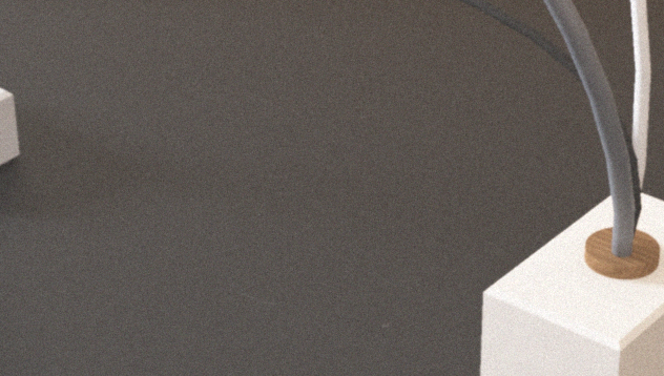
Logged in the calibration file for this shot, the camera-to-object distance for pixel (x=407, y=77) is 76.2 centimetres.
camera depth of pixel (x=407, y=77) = 76.2 centimetres.
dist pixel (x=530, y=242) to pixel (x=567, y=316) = 16.9 centimetres.
